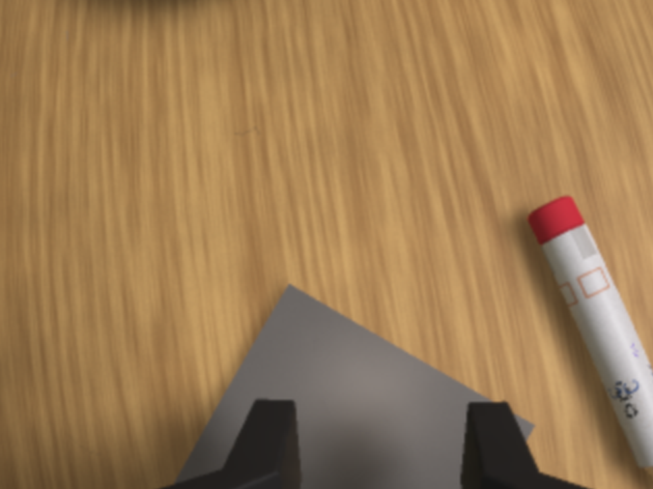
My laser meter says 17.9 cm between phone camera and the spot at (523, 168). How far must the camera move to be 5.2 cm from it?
12.7 cm
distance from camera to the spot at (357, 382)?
16.5 cm
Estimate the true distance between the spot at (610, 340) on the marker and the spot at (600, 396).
2.1 cm
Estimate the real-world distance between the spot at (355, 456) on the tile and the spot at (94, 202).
11.2 cm
